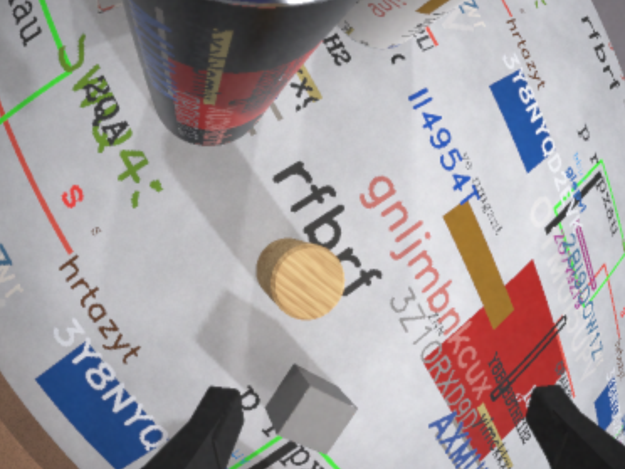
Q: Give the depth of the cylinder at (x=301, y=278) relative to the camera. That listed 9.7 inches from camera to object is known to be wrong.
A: Approx. 5.8 inches
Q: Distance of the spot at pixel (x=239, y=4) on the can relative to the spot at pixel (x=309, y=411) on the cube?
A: Approx. 6.3 inches
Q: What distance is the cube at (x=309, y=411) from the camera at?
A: Approx. 6.4 inches
